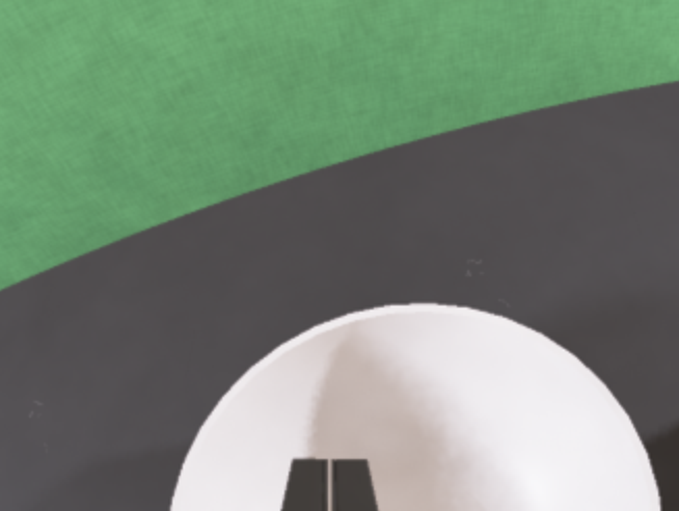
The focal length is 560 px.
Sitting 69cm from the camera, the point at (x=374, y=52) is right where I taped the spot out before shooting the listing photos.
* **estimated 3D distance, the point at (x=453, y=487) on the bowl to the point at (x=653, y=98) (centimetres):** 31.1
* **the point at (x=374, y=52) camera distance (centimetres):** 69
